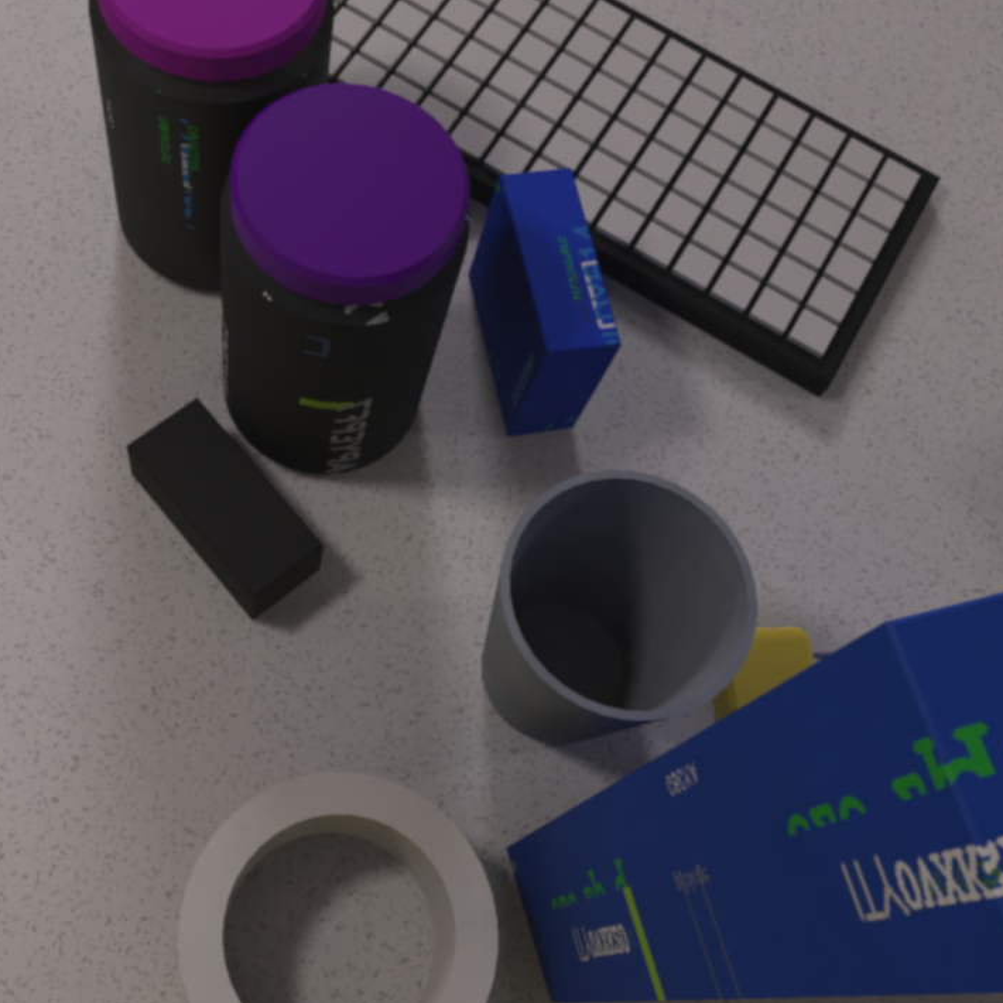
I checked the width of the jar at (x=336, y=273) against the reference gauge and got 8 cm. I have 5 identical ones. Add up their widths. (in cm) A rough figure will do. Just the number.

40

